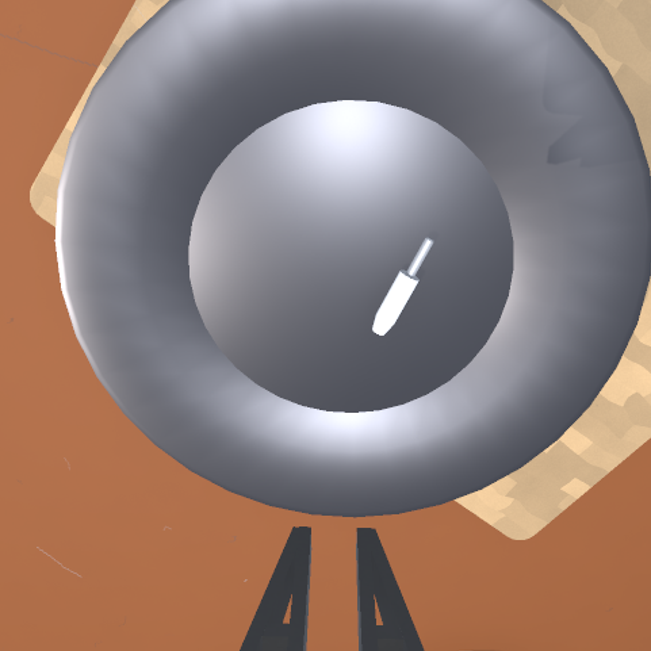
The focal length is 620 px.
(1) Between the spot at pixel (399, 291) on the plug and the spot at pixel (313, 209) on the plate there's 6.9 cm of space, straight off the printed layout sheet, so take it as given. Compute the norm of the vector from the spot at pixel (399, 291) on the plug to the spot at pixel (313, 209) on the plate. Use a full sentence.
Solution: The straight-line distance between the spot at pixel (399, 291) on the plug and the spot at pixel (313, 209) on the plate is 6.9 cm.
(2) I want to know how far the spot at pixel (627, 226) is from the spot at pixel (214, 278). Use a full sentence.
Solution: The segment joining the spot at pixel (627, 226) and the spot at pixel (214, 278) has a length of 23.6 cm.
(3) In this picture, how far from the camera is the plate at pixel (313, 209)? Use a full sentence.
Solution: The camera sees the plate at pixel (313, 209) at a depth of 35.5 cm.
